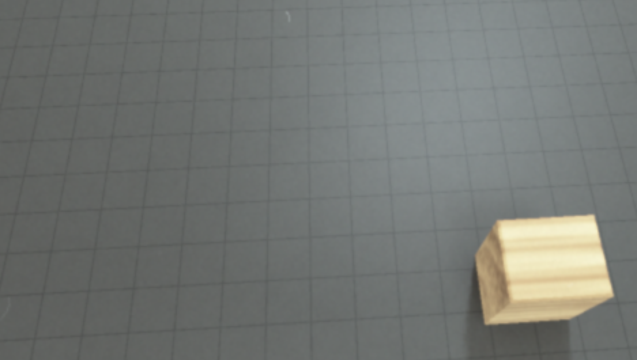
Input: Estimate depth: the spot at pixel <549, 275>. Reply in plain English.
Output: It's 0.163m away.
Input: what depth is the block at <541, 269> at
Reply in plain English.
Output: Around 0.164m.
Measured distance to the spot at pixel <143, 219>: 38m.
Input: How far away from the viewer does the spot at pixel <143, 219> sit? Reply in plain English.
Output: About 0.234m, going by the photo. Is 38m a typo?
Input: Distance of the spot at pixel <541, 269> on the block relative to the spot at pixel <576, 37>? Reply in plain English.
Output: I'd say 0.149m.
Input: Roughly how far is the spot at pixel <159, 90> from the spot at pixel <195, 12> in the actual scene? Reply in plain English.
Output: Somewhere around 0.049m.
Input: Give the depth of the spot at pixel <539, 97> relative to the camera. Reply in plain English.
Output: It's 0.242m away.
